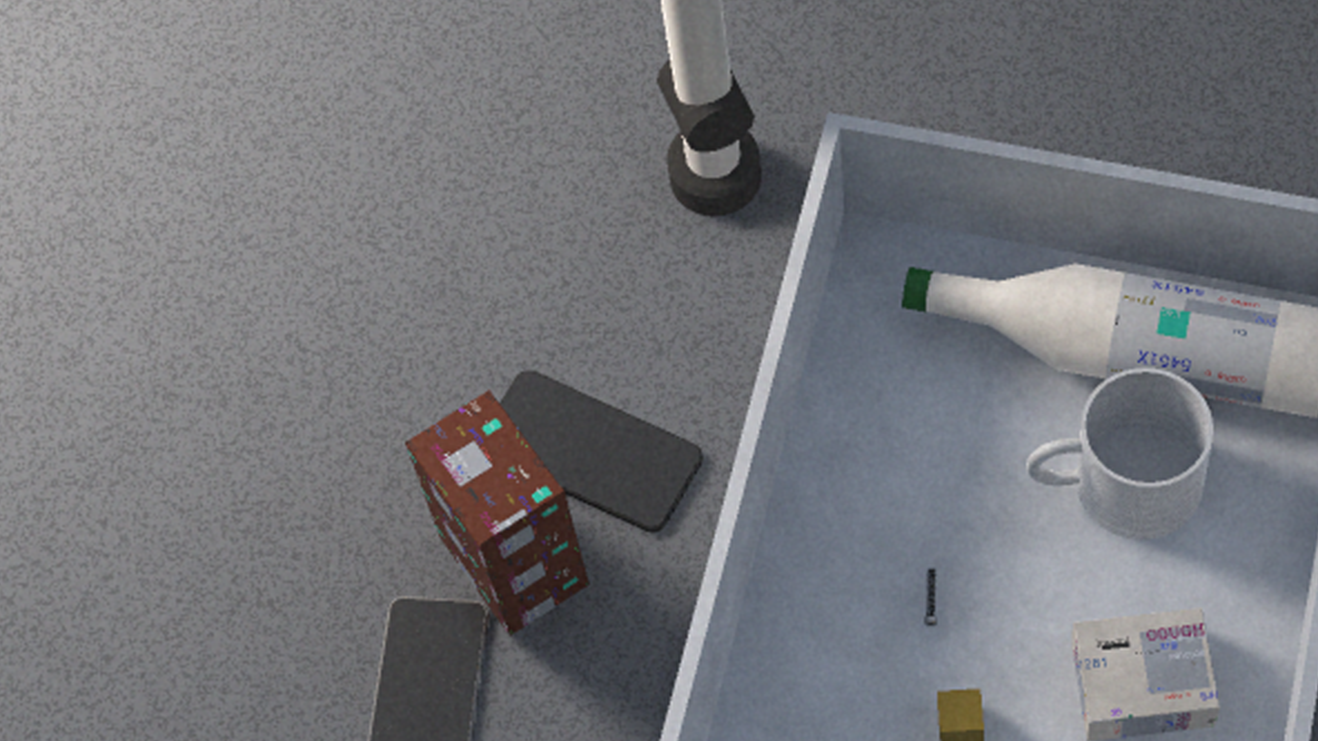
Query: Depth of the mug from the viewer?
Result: approx. 2.1 meters
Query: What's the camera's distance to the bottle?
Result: approx. 2.1 meters
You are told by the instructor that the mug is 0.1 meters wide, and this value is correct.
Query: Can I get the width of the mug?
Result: 0.1 meters
